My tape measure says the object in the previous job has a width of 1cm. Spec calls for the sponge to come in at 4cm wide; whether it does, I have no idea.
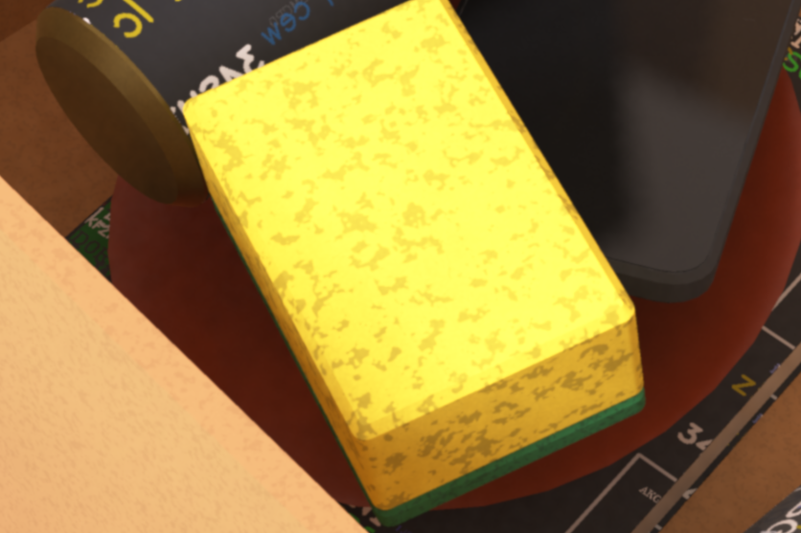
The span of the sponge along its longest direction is 9cm.
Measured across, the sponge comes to 6cm.
